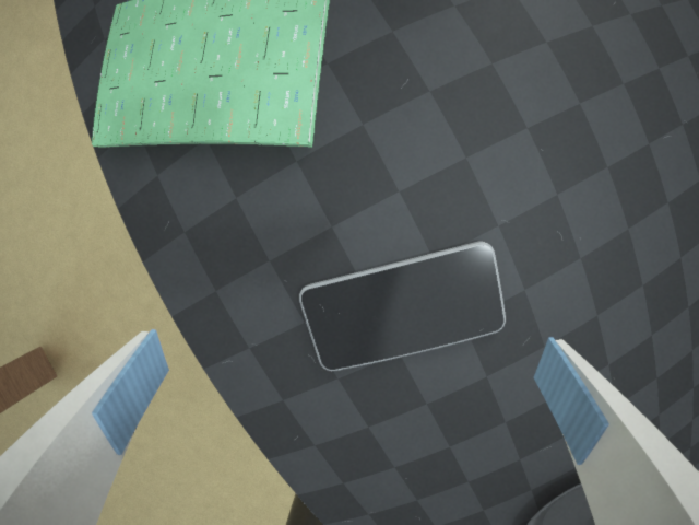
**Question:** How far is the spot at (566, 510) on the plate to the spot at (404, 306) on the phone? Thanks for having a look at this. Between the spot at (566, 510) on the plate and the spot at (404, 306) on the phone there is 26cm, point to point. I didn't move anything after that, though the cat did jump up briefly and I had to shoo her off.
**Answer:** 26cm, as you mentioned.

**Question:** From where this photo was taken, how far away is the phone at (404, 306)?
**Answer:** 20.6cm.

